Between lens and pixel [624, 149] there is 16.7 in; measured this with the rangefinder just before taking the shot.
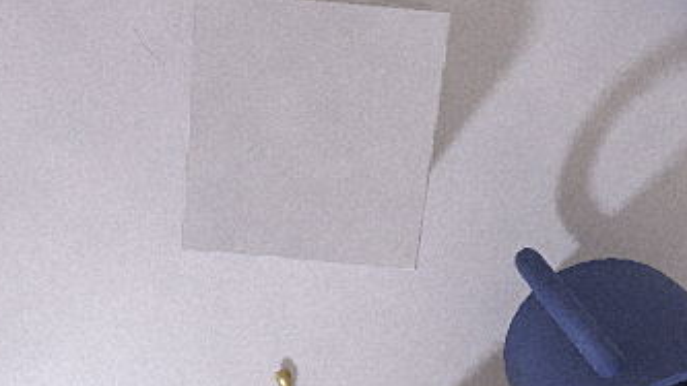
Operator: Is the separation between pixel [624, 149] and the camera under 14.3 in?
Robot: Nope
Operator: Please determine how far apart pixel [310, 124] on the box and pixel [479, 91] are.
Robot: Roughly 4.7 in
